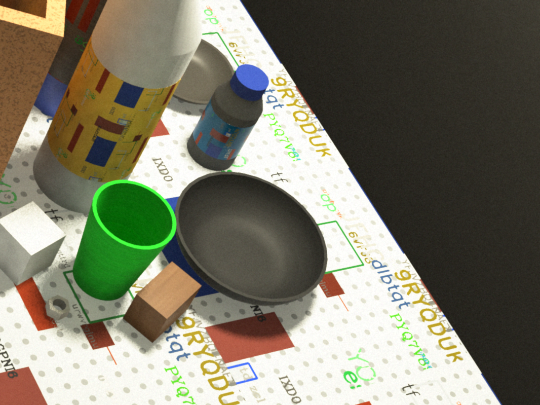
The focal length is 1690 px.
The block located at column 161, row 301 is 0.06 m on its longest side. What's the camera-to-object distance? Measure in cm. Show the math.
Actual size ≈ 6.0 cm, as given
Edges: (135, 328), (188, 275)
Size in the image = √((188 − 135)² + (328 − 275)²) = 75 px
Depth = focal length × actual size / size in the image = 1690 × 6.0 / 75 = 135.2 cm
